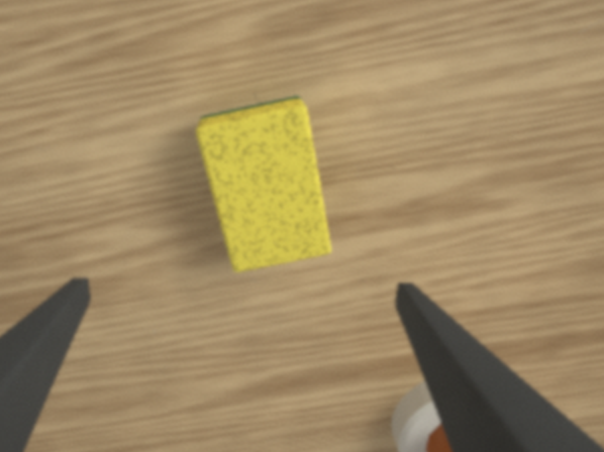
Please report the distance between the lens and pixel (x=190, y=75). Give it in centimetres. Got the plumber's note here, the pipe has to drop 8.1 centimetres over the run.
23.3 centimetres

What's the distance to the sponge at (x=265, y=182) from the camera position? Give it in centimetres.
23.9 centimetres

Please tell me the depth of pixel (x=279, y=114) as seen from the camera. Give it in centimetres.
22.3 centimetres

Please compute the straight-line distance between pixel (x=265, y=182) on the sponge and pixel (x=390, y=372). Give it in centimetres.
18.2 centimetres

